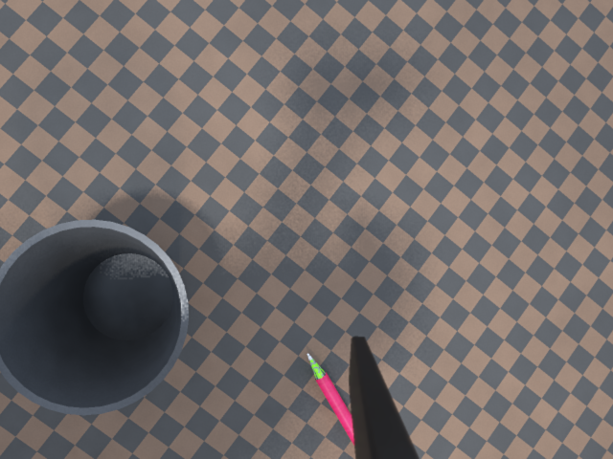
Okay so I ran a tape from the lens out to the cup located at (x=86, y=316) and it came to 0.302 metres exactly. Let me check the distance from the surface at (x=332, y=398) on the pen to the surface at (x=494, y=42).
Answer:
0.252 metres
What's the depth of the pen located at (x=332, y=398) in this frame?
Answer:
0.319 metres
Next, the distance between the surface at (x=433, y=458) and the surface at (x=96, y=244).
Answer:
0.241 metres
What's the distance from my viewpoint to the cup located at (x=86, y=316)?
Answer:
0.302 metres
